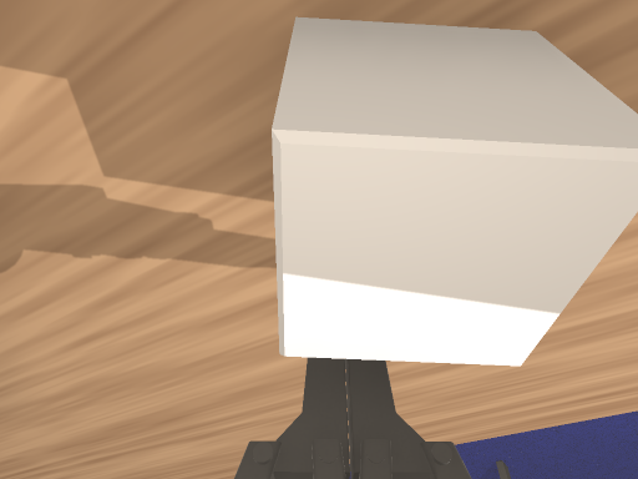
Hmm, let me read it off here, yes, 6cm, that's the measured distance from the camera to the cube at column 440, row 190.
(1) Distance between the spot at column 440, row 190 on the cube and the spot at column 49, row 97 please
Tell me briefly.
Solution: I get 11.1cm.
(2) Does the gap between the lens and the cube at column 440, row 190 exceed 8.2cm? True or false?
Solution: False
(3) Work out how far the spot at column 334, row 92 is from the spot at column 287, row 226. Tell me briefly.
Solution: 2.3cm
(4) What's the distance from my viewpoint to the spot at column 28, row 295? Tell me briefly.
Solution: Depth: 17.1cm.
